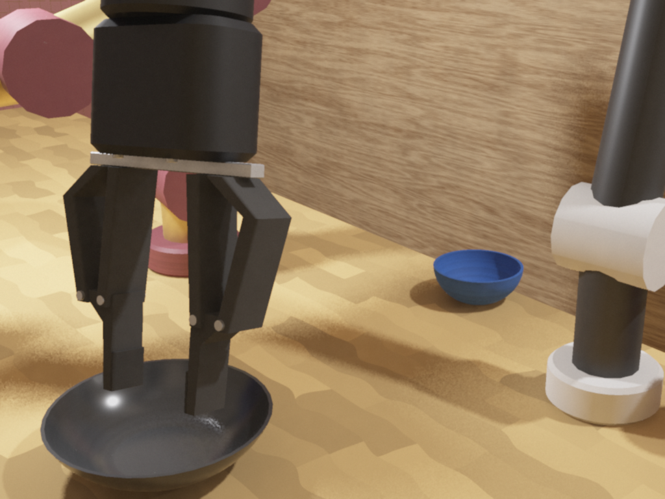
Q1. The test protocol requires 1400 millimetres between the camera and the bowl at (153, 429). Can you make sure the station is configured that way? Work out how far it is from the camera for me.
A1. 779 millimetres

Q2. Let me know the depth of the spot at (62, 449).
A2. 716 millimetres

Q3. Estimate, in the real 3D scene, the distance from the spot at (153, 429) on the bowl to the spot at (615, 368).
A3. 387 millimetres

